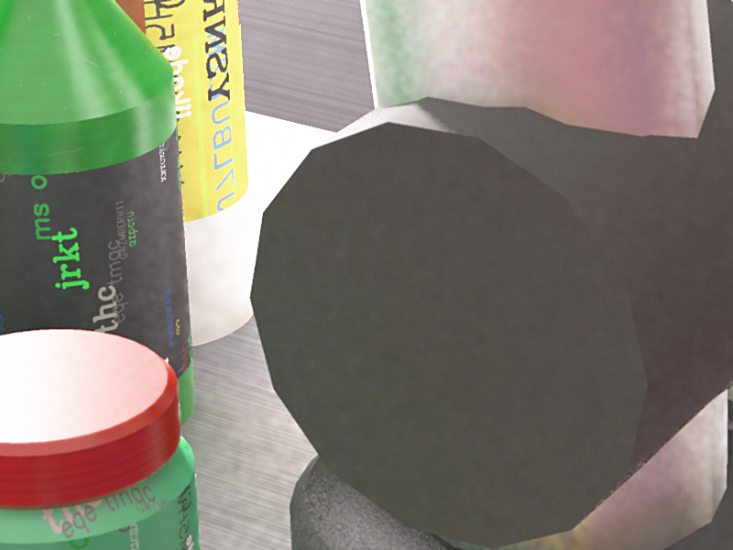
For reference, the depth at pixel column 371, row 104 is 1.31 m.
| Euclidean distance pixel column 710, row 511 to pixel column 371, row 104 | 0.57 m. |
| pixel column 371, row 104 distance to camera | 1.31 m. |
